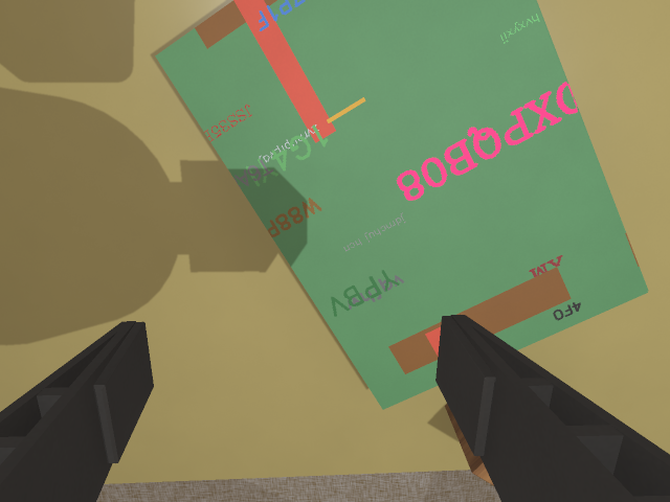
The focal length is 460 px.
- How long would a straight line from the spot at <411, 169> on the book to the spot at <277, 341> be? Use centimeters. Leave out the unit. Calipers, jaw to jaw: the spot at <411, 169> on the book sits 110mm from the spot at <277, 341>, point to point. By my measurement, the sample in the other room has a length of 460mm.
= 11
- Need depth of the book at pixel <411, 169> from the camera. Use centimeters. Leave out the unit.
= 18.3
